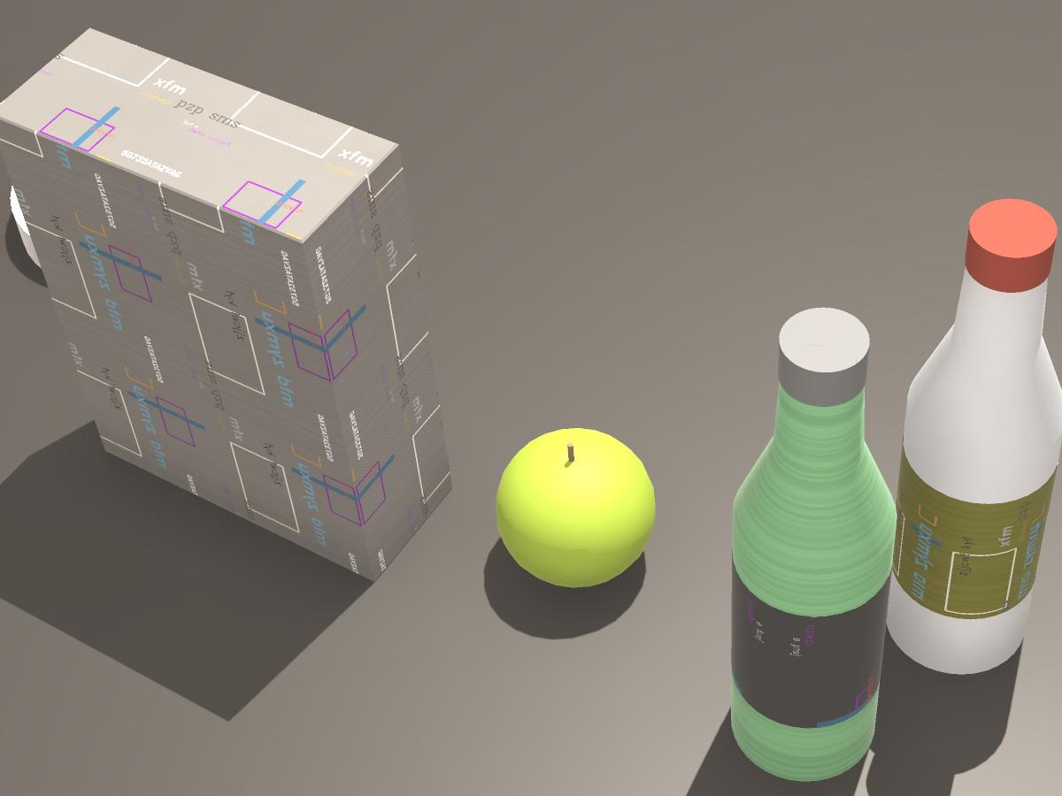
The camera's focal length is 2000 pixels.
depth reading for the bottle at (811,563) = 28.2 inches
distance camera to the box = 31.5 inches
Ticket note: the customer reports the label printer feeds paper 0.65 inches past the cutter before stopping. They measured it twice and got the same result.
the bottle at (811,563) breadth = 2.3 inches
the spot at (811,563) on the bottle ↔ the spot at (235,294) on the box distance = 10 inches
